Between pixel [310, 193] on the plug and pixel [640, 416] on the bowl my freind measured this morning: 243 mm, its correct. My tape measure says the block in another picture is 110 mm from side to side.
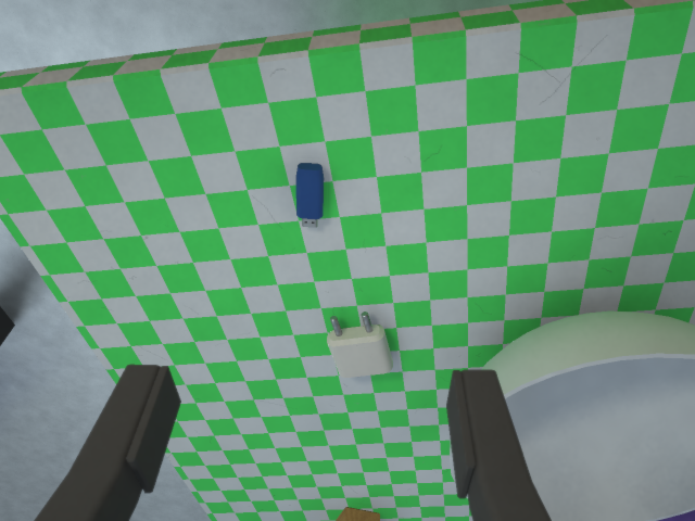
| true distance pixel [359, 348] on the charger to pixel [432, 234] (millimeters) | 78 |
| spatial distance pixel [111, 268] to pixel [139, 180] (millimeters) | 60 |
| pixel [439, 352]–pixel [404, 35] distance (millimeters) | 177 |
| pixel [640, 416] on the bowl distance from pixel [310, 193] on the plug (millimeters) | 243 |
